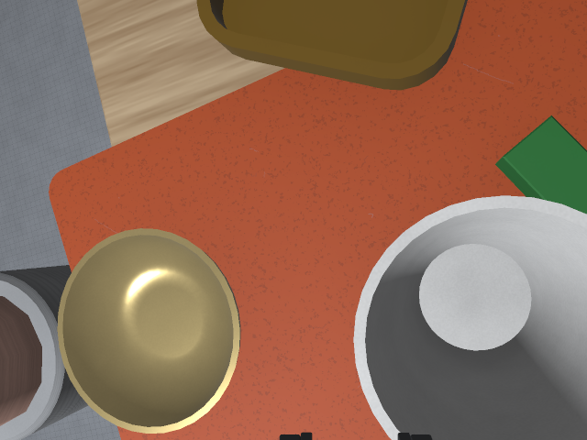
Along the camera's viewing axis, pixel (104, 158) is 27.9 cm out.
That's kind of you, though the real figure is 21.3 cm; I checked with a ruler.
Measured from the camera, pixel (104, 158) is 21.3 cm away.
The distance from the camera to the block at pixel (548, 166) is 15.2 cm.
